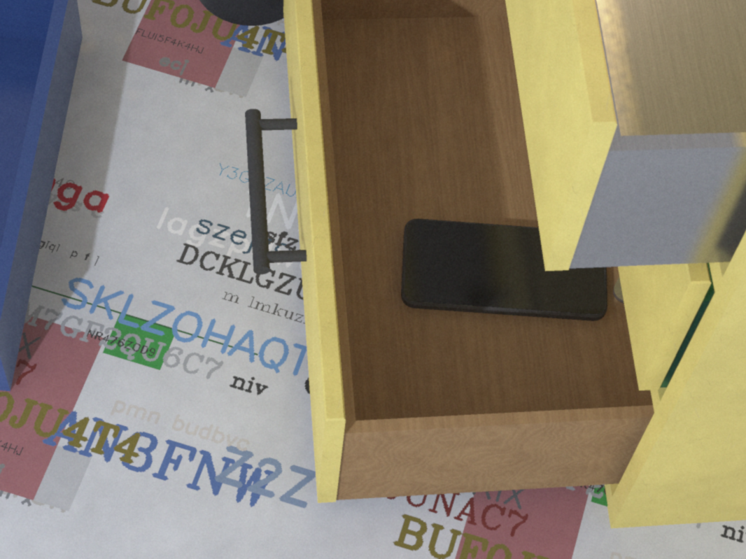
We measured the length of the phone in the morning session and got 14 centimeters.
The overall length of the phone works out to 14 centimeters.
